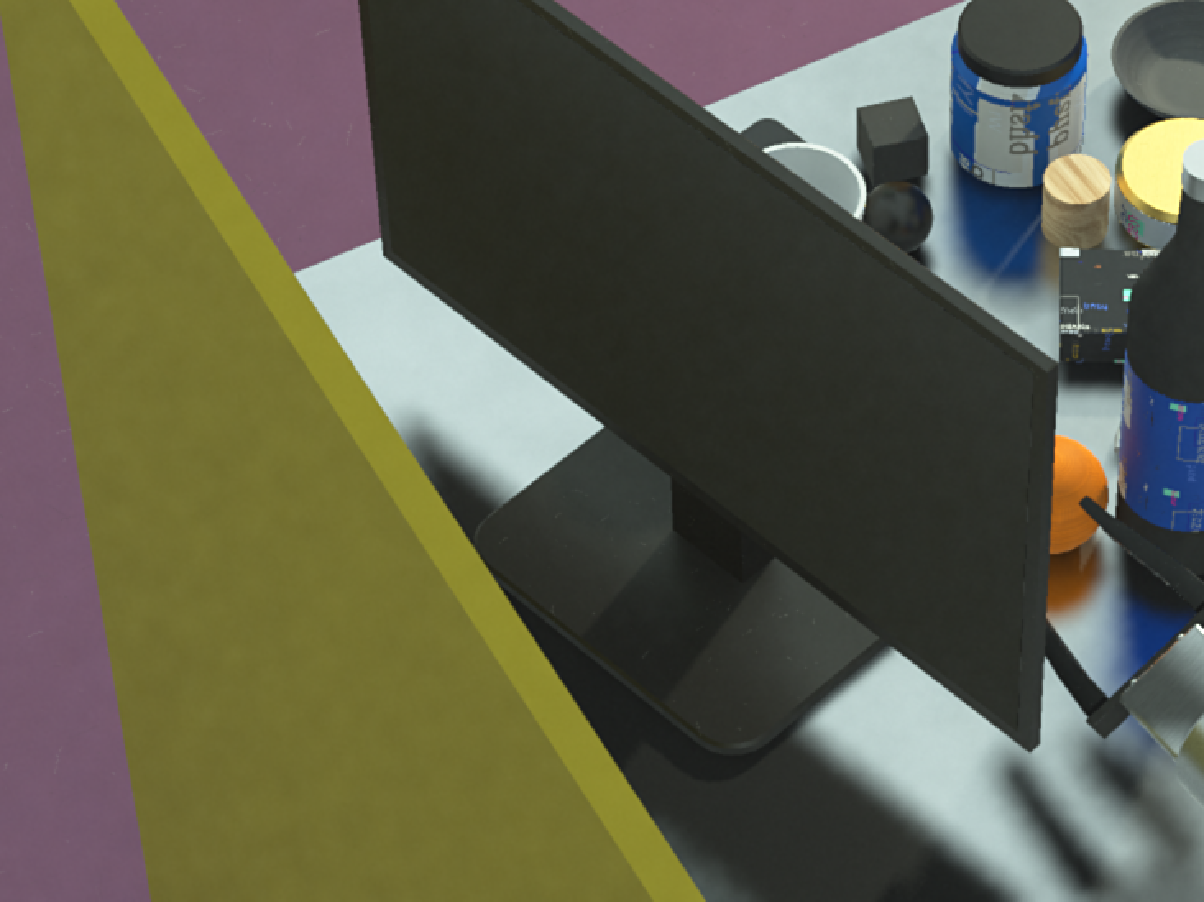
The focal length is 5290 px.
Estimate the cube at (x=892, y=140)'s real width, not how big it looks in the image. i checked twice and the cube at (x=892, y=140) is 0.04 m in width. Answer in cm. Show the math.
Physical span = 4.0 cm (your figure)
So the width is 4.0 cm.
